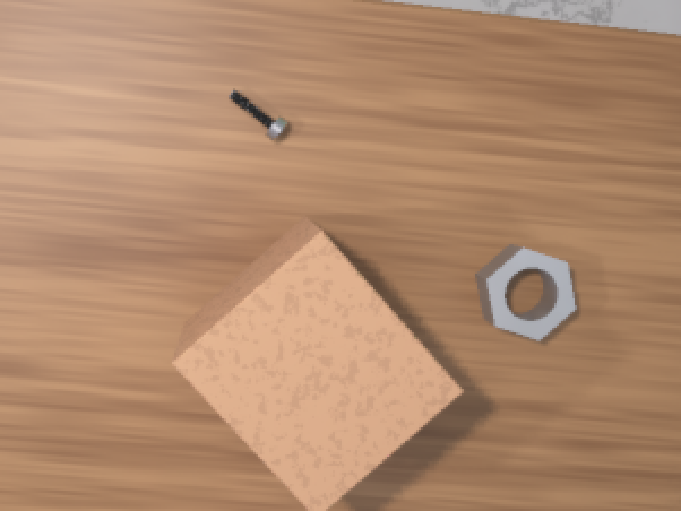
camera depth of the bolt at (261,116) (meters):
0.419
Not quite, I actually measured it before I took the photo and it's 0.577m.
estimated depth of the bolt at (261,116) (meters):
0.577
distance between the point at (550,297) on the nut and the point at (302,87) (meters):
0.211
